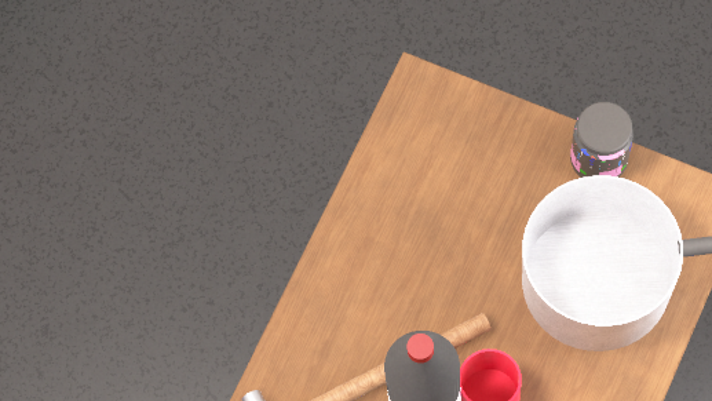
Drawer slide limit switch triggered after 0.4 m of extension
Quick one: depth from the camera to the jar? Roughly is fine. roughly 2.3 m
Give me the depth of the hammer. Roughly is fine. roughly 2.3 m
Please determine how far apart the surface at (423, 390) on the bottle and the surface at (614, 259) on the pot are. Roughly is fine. roughly 0.4 m
